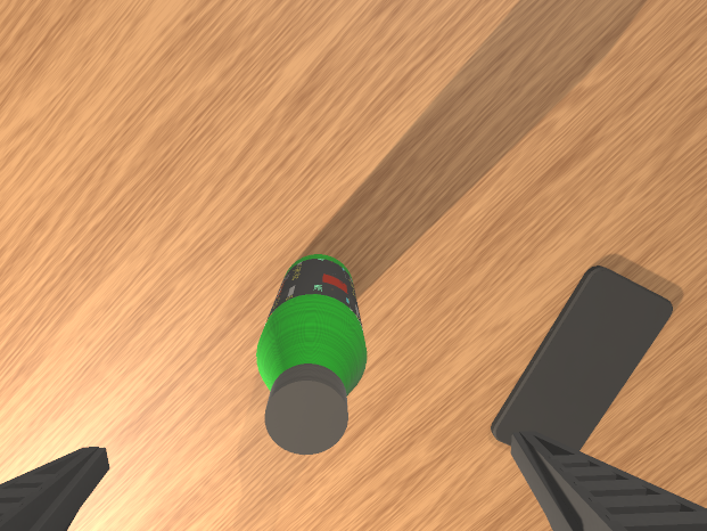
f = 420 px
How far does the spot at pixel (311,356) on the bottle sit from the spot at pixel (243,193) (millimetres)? 162 millimeters
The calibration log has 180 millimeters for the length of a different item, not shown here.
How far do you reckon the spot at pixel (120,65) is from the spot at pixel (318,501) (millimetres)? 357 millimeters
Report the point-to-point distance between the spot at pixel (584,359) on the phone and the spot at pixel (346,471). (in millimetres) 209 millimeters
